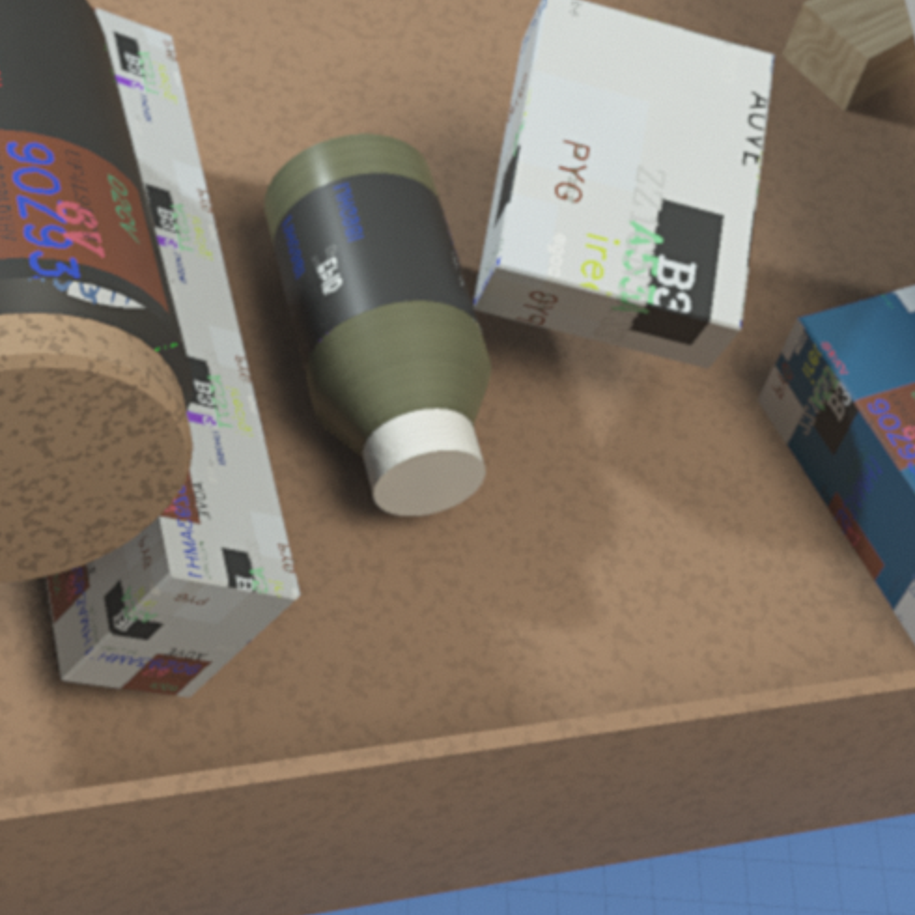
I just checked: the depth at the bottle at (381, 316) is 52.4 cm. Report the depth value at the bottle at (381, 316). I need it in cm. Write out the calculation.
Distance = 52.4 cm (as stated)
So the depth is 52.4 cm.
